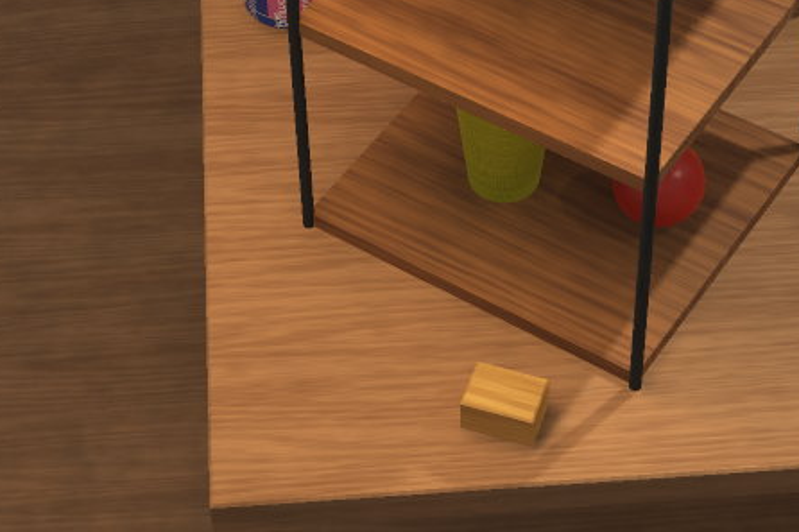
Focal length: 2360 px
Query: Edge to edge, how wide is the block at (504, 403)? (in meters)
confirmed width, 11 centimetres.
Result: 0.11 meters
